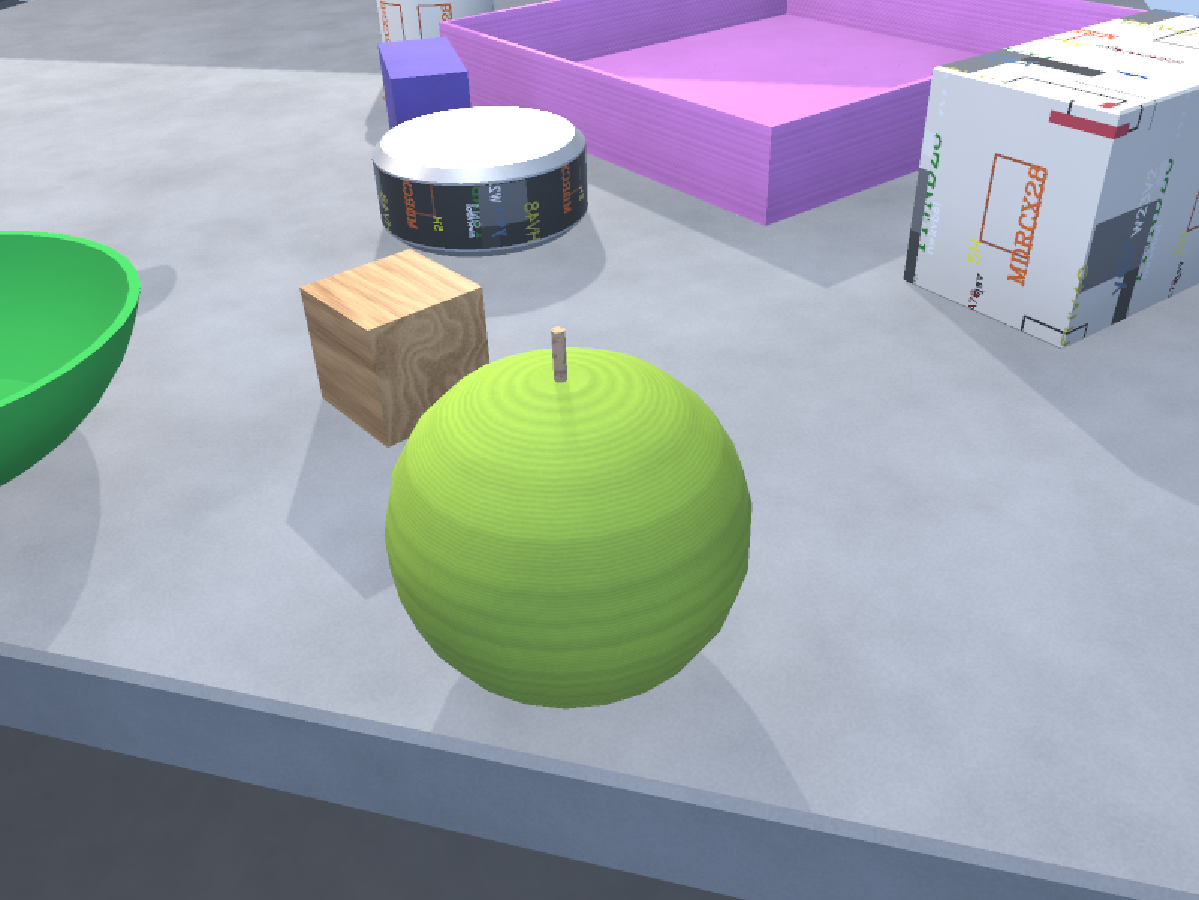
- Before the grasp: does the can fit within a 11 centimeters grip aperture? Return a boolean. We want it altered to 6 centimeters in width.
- true
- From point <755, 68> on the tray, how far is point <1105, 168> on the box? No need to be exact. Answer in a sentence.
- The Euclidean distance from point <755, 68> on the tray to point <1105, 168> on the box measures 34 centimeters.
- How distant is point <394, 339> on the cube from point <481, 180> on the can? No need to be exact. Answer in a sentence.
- The Euclidean distance from point <481, 180> on the can to point <394, 339> on the cube measures 12 centimeters.
